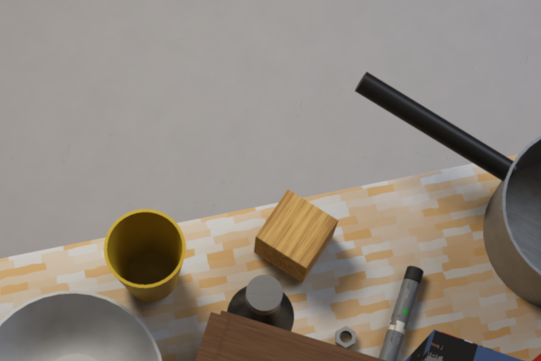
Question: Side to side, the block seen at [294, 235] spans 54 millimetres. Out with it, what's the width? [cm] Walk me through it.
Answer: Physical size ≈ 5.4 cm (your figure)
So the width is 5.4 cm.
